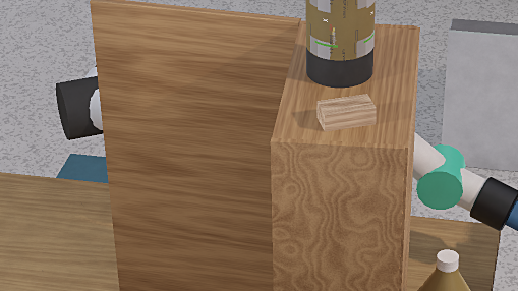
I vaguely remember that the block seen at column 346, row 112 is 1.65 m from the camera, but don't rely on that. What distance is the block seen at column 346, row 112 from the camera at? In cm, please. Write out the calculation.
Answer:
Physical size: about 7.4 cm
Endpoints: (316, 117), (376, 108)
Apparent size = sqrt((376 - 316)^2 + (117 - 108)^2) = 61 px
Focal length: about 1430 px
Distance = focal length * physical size / apparent size = 1430 * 7.4 / 61 = 173.5 cm
